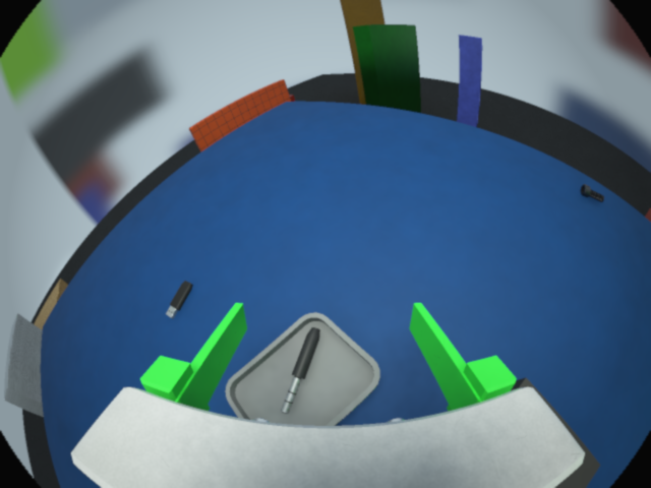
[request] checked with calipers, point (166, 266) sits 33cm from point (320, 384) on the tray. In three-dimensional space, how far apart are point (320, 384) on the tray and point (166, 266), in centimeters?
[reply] Straight line: 33cm.
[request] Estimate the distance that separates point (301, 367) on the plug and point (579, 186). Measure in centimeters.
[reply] It comes to 58.6cm.
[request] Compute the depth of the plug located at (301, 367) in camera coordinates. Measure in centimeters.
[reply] The depth is 19.2cm.
